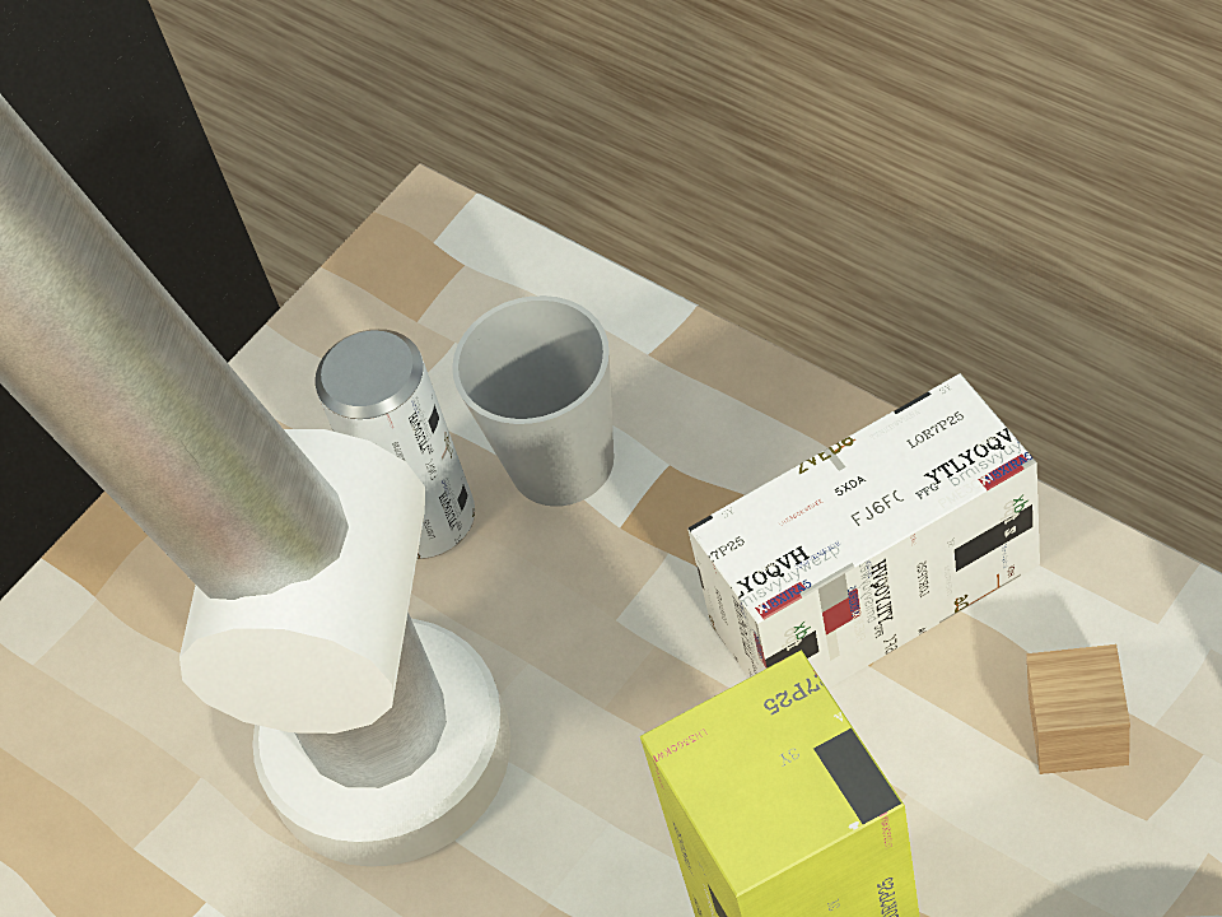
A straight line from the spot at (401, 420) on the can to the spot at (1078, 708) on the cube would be 34cm long.
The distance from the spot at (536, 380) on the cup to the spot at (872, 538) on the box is 23cm.
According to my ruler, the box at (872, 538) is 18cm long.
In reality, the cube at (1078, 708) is 4cm wide.
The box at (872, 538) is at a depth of 119cm.
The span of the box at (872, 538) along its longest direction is 18cm.
